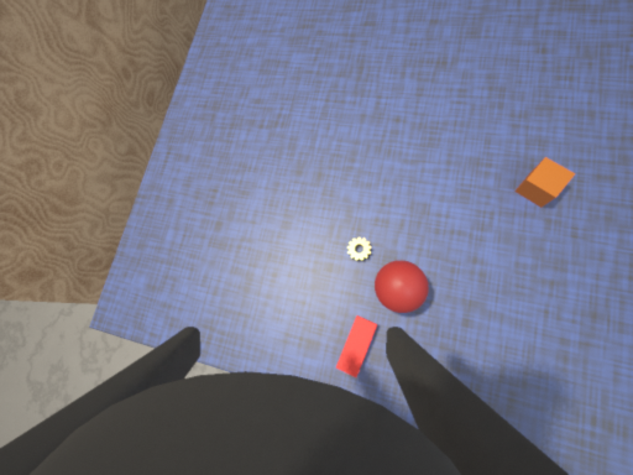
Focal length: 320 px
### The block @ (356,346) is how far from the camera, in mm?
The depth is 309 millimeters.

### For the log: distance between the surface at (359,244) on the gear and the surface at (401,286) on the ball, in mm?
~76 millimeters

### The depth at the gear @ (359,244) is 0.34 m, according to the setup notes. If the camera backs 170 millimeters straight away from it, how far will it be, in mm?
It works out to 510 millimeters.

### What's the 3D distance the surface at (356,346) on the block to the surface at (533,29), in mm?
I get 413 millimeters.

